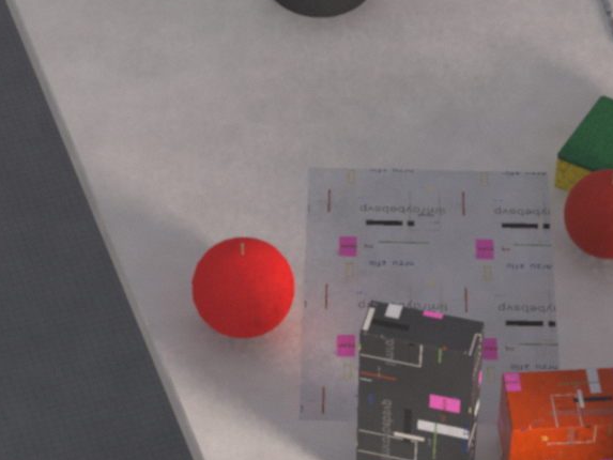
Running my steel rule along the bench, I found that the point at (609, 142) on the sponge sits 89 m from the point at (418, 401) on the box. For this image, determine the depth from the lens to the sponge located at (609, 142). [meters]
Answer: It's 2.18 m away.
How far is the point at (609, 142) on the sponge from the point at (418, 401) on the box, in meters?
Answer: 89 m can't be right. It looks like about 0.41 m.
